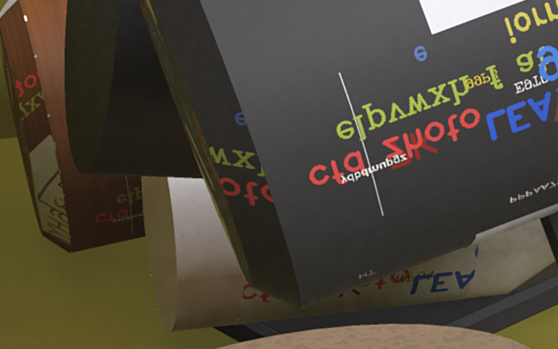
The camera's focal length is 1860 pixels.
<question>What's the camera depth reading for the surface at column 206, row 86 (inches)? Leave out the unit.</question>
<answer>10.6</answer>
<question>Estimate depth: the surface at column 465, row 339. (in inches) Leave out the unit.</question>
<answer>15.3</answer>
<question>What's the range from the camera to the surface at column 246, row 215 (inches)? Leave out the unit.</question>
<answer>10.8</answer>
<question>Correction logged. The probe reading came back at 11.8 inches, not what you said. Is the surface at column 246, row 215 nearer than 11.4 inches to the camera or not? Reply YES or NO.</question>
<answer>NO</answer>
